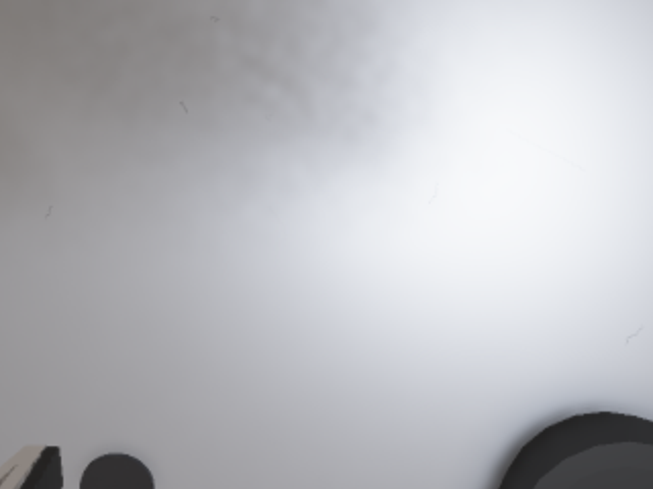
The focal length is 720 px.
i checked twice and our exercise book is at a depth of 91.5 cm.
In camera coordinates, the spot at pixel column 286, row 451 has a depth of 21.2 cm.
